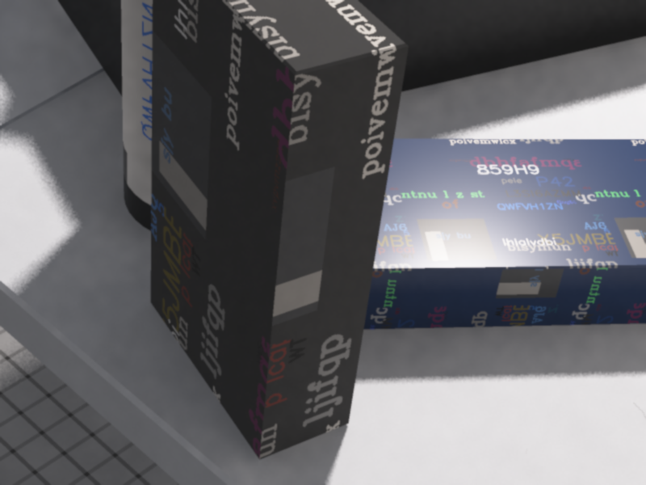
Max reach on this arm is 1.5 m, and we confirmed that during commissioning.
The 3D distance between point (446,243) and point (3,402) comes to 0.91 m.
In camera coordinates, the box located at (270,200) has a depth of 0.4 m.
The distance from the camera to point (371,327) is 0.54 m.
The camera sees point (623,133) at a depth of 0.66 m.
